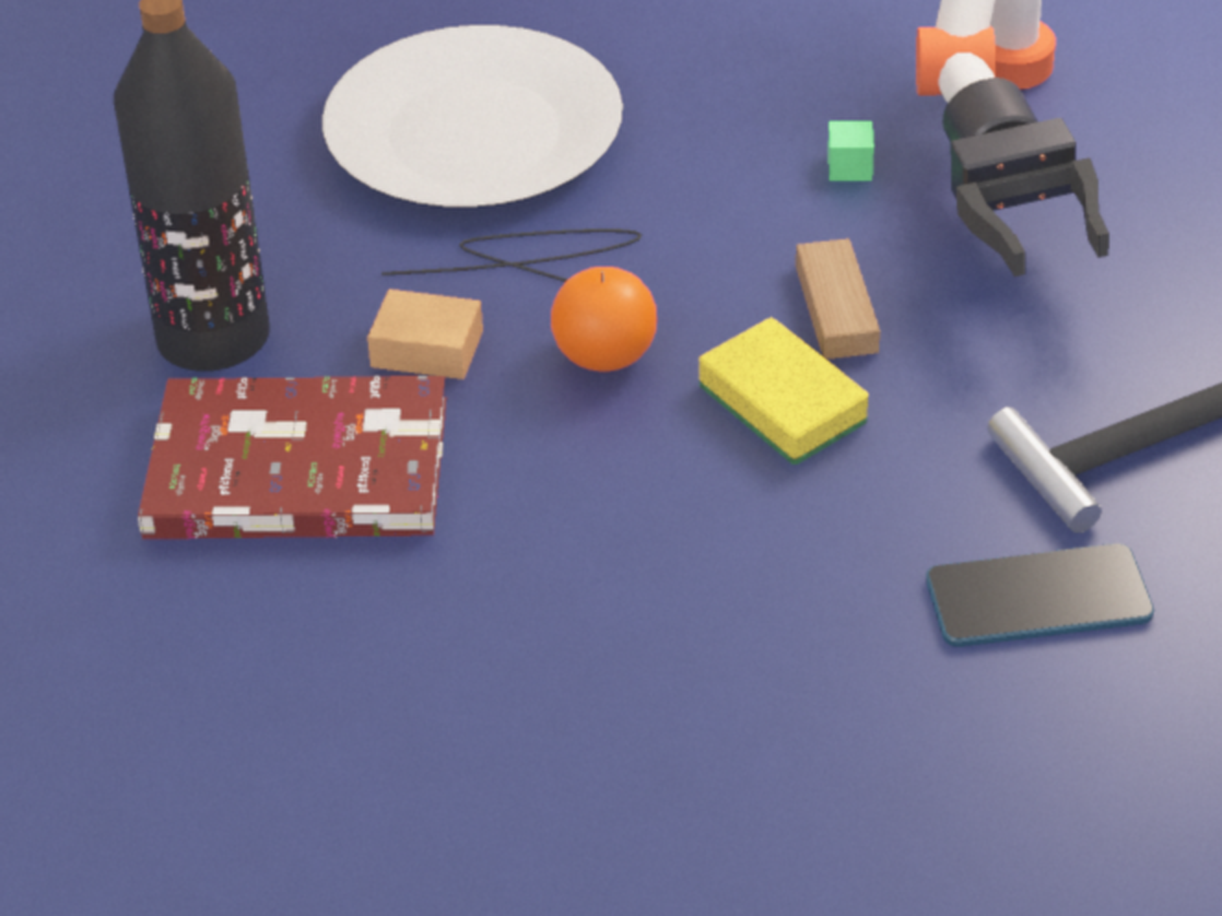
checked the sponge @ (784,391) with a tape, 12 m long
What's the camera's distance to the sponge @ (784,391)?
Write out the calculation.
12 m can't be right, so I'll go by the picture.
Real span ≈ 11.5 cm
Edge pixels: (727, 342), (840, 437)
Span in pixels = √((840 − 727)² + (437 − 342)²) = 148 px
Focal length ≈ 2650 px
Distance from the camera = focal length × real span / span in pixels = 2650 × 11.5 / 148 = 205.9 cm
